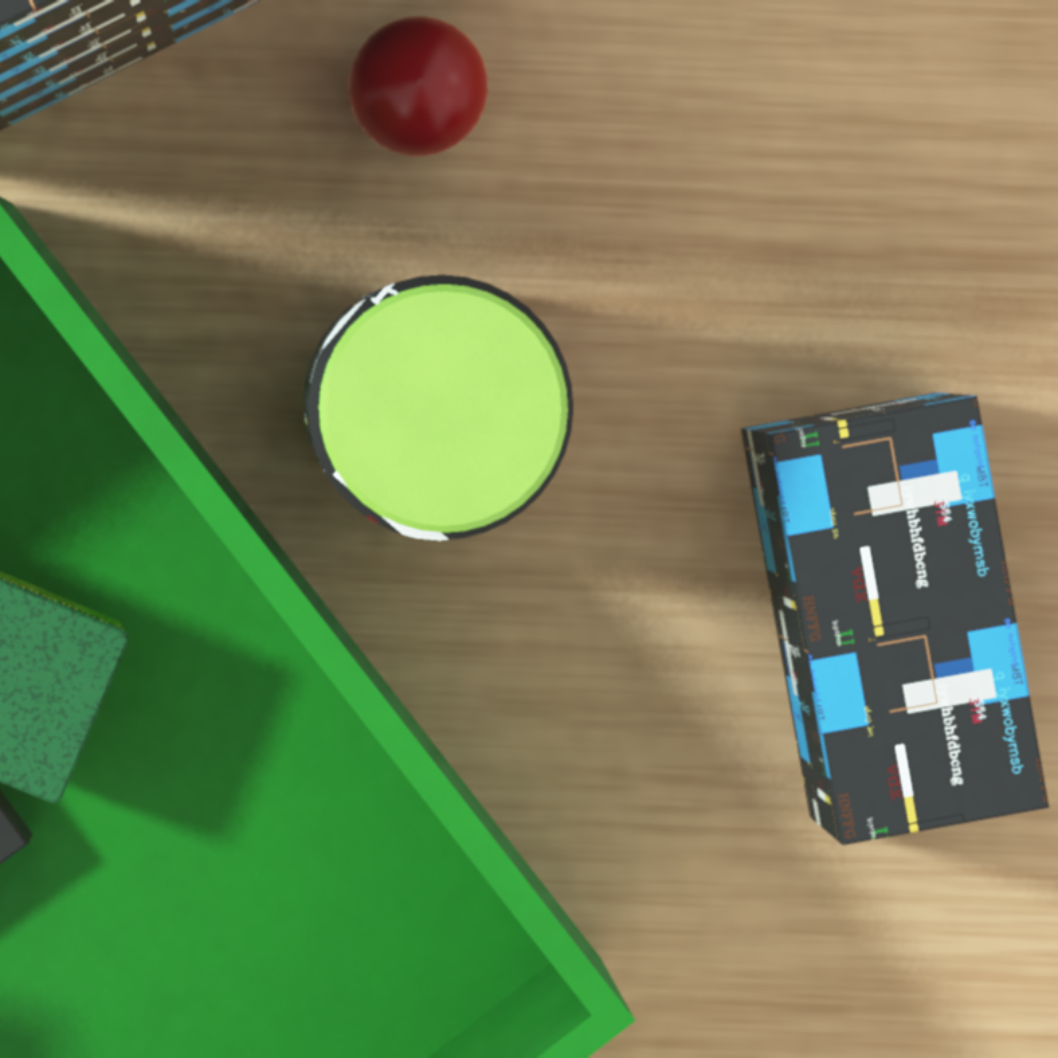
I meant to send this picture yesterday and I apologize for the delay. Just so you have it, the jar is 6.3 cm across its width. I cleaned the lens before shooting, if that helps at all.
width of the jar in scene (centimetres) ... 6.3
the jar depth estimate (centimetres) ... 96.3
